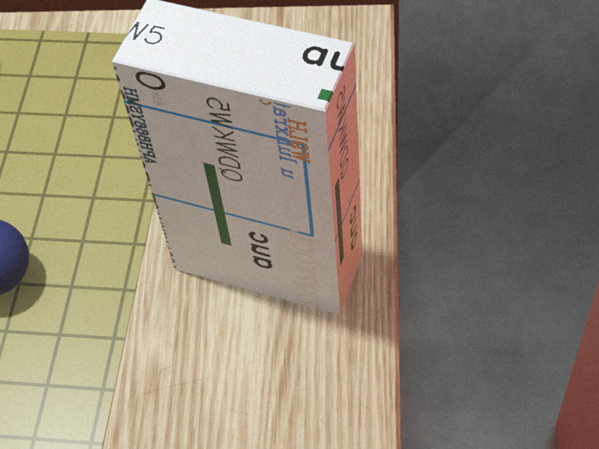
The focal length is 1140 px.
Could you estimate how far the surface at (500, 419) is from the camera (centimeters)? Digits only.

122.4

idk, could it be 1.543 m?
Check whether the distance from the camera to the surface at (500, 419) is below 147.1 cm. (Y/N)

Y.

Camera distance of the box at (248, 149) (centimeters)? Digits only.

47.7

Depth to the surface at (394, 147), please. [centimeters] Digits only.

62.9

